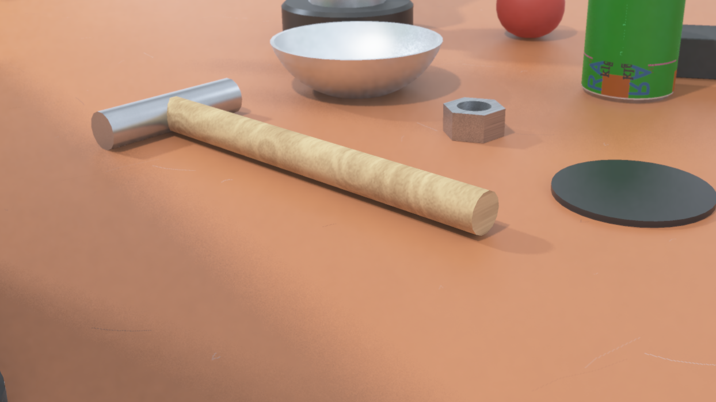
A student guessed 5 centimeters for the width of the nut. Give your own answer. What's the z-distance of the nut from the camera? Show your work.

Physical size ≈ 4.2 cm
Edges: (443, 117), (504, 122)
Apparent size = √((504 - 443)² + (122 - 117)²) = 61 px
Focal length ≈ 870 px
Distance = focal length × physical size / apparent size = 870 × 4.2 / 61 = 59.9 cm
